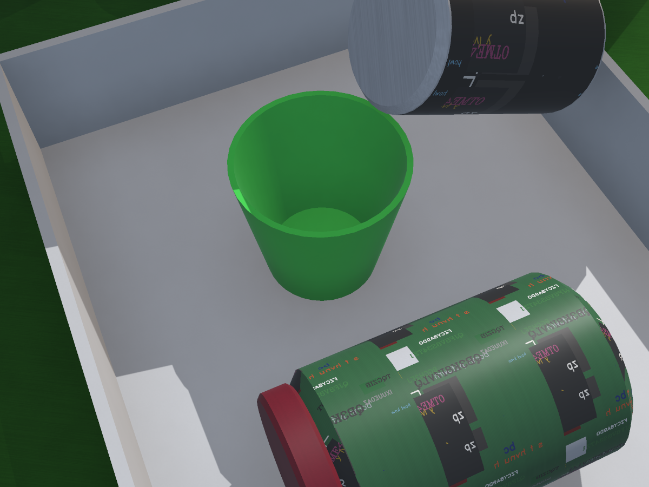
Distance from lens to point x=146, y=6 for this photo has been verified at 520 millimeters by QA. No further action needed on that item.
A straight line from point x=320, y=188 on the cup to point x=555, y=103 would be 123 millimeters long.
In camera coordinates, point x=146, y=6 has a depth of 520 millimeters.
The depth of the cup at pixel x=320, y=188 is 416 millimeters.
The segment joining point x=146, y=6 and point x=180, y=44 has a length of 102 millimeters.
